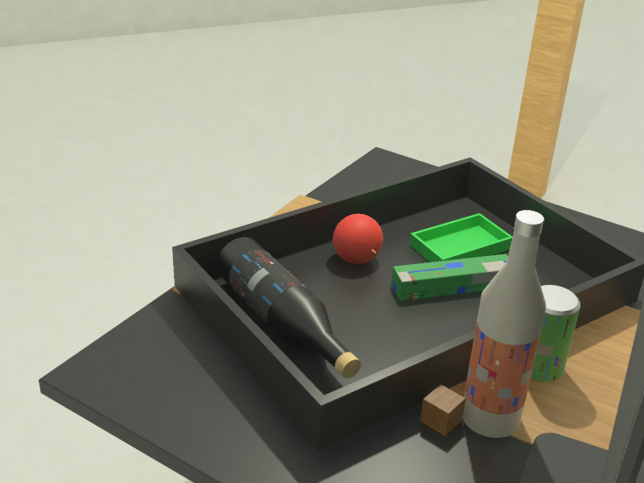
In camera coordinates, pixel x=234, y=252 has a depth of 51 in.
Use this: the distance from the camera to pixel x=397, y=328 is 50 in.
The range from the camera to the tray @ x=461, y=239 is 58.2 in.
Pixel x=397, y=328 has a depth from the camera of 50 in.
